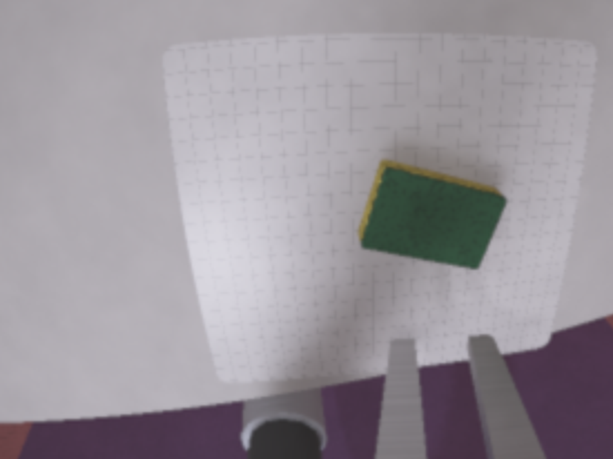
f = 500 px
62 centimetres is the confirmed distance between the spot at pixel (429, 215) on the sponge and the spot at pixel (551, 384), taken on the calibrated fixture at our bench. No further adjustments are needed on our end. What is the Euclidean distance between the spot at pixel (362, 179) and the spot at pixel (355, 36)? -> 11 centimetres.
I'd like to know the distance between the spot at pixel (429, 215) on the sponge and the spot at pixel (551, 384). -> 62 centimetres.
